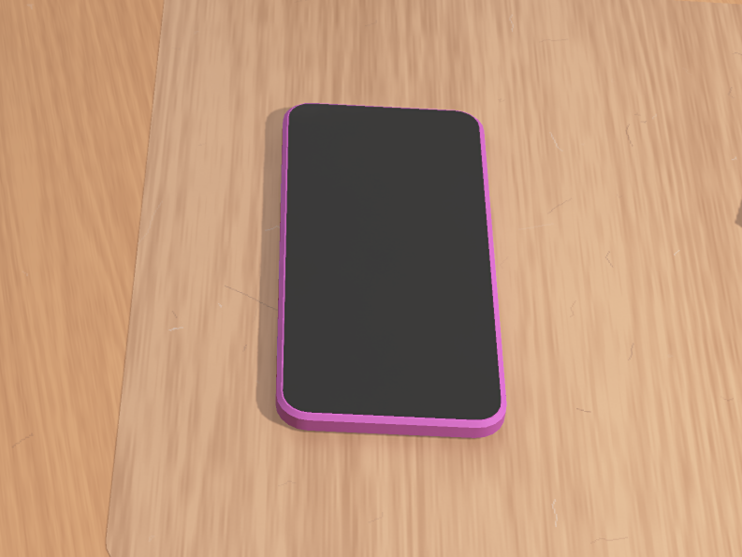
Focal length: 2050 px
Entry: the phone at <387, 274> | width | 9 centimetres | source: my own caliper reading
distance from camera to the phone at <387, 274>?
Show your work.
Physical size = 9.0 cm (your figure)
Edge pixels: (278, 267), (495, 273)
Size in pixels = √((495 − 278)² + (273 − 267)²) = 217 px
Distance from the camera = focal length × physical size / size in pixels = 2050 × 9.0 / 217 = 85.0 cm
